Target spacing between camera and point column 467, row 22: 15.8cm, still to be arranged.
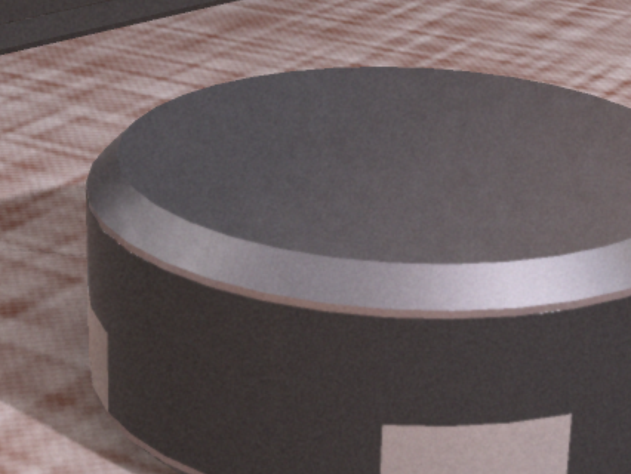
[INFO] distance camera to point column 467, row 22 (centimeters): 45.3
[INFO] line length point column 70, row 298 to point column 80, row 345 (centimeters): 1.7
